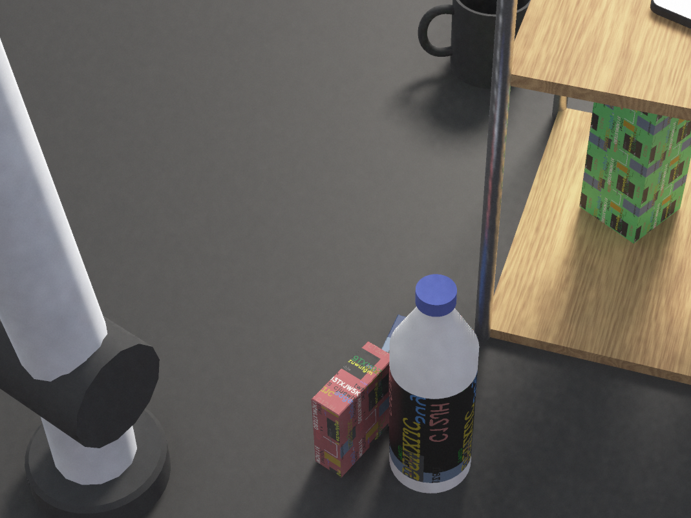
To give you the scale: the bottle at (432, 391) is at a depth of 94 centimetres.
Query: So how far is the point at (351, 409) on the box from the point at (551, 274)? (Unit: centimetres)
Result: Around 24.8 centimetres.
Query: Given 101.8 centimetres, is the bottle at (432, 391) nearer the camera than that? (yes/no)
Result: Yes.
